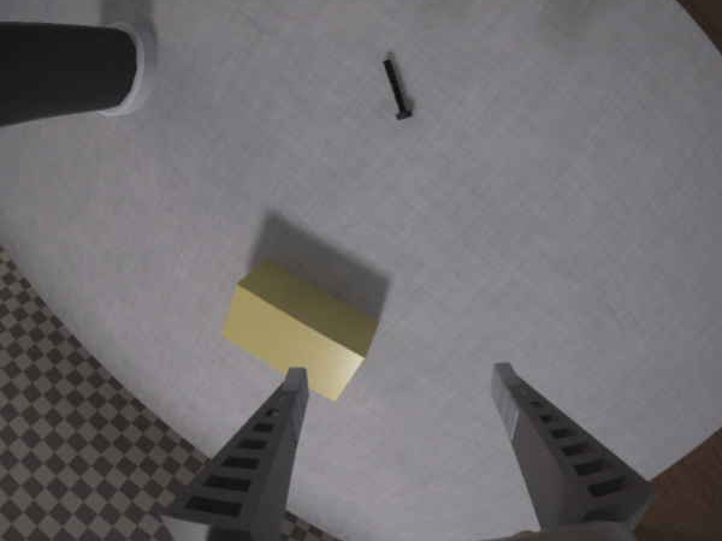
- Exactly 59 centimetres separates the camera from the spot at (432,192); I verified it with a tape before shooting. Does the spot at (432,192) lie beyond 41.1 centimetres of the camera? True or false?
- True
